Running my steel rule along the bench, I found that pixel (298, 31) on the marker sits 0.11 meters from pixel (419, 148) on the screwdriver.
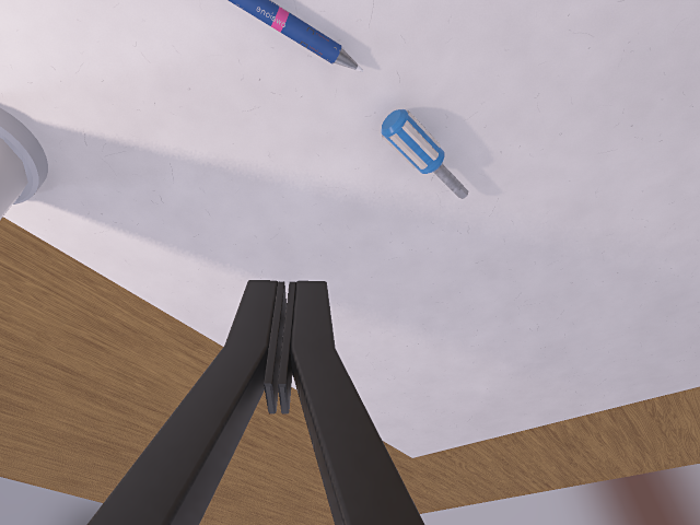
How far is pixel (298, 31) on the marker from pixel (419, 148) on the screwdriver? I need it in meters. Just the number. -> 0.11
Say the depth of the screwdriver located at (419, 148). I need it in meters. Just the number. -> 0.301
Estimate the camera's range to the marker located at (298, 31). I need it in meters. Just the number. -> 0.252
